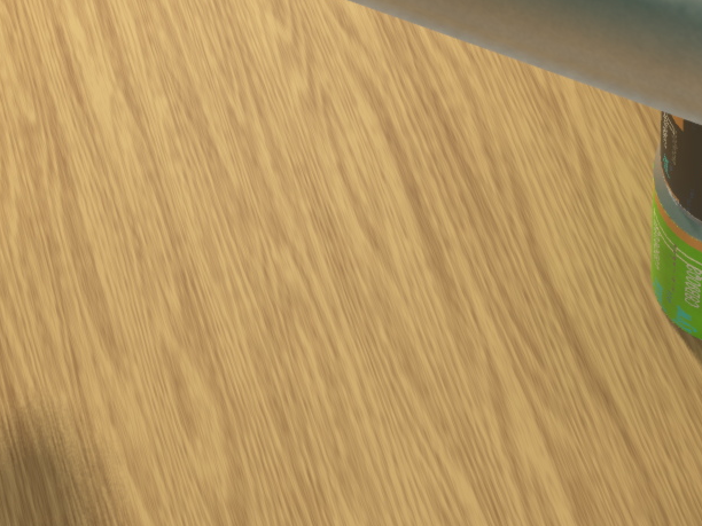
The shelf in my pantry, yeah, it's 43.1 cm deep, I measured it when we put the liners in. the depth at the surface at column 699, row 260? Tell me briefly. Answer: It's roughly 68.2 cm from the lens.
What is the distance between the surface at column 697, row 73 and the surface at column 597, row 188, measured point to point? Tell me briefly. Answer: About 58.6 cm apart.
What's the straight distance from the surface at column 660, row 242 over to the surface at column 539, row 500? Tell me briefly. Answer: Looks like 13 cm.
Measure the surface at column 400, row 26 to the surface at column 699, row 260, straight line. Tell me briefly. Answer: About 24.7 cm apart.
